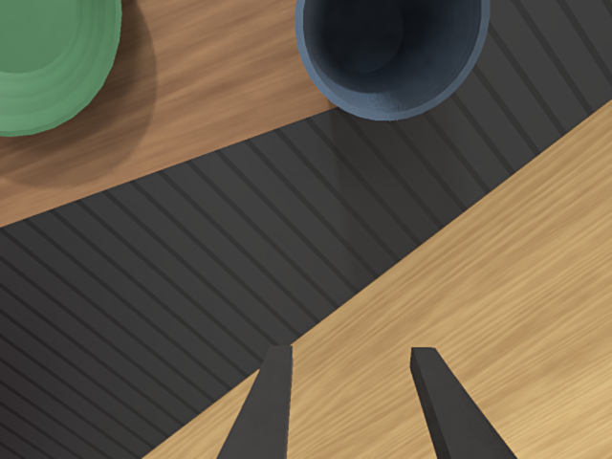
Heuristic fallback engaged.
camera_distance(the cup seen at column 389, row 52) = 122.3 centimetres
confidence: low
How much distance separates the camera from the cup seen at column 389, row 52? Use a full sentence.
The z-distance from the camera to the cup seen at column 389, row 52 is 25.6 centimetres.
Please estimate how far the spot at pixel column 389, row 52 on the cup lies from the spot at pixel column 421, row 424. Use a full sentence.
The distance from the spot at pixel column 389, row 52 on the cup to the spot at pixel column 421, row 424 is 114.4 centimetres.
